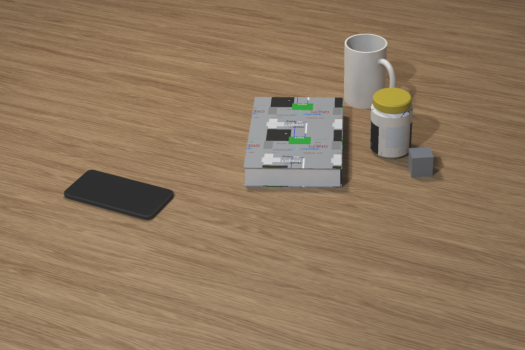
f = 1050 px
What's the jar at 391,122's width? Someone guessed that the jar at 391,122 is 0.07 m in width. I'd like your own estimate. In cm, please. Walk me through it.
Distance ≈ 160.0 cm
Edge pixels: (370, 122), (412, 124)
Size in pixels = √((412 - 370)² + (124 - 122)²) = 42 px
True size = distance × size in pixels / focal length = 160.0 × 42 / 1050 = 6.4 cm
